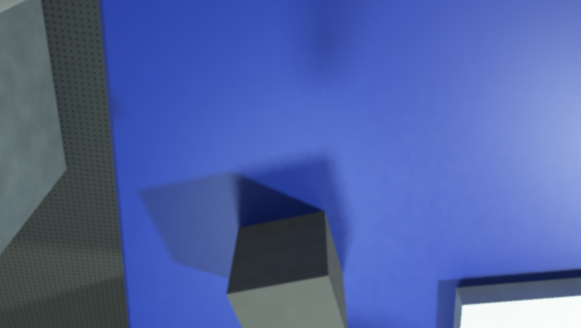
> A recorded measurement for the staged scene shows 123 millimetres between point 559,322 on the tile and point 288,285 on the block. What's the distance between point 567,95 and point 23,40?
Straight line: 769 millimetres.
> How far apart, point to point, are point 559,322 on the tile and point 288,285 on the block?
It's 123 millimetres, as stated.
